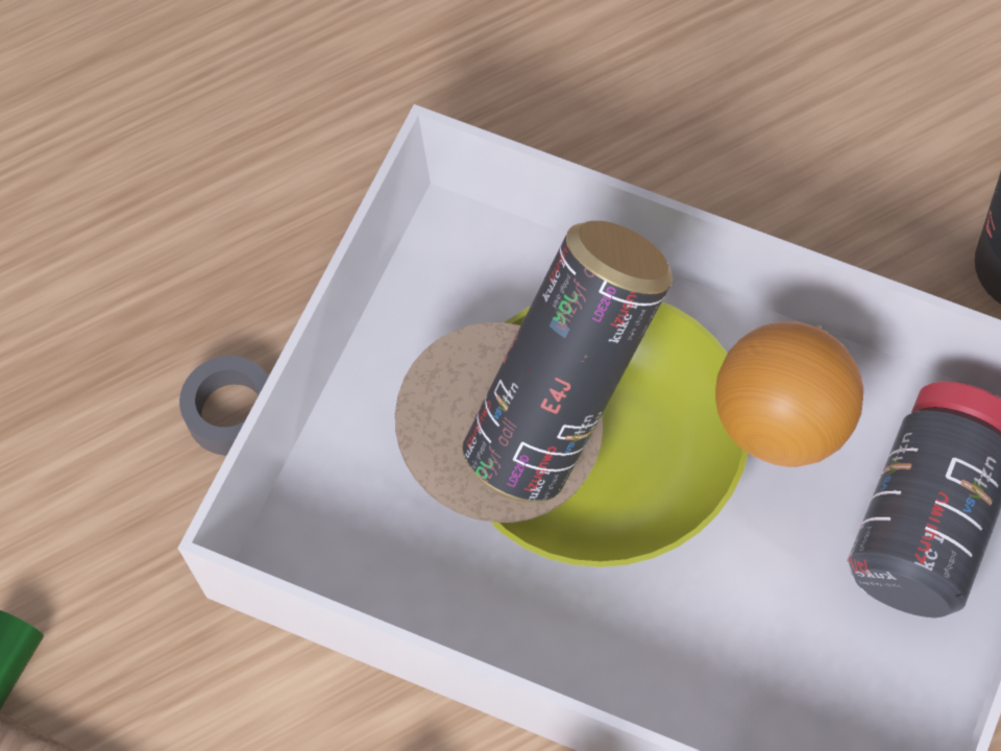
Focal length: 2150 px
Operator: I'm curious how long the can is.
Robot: approximately 14 centimetres
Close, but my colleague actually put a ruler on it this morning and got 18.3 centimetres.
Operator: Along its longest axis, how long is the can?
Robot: 18.3 centimetres
